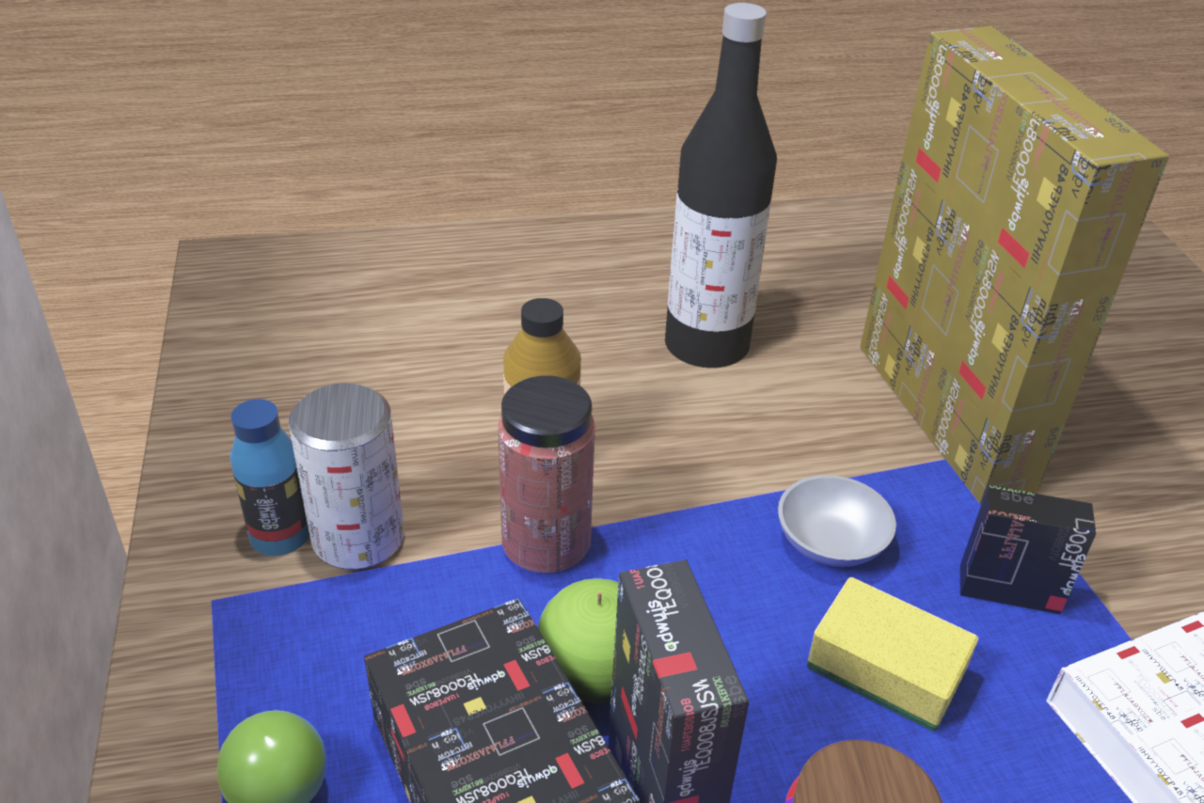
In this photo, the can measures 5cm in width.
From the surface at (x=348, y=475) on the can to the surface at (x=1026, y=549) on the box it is 36cm.
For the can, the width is 5cm.
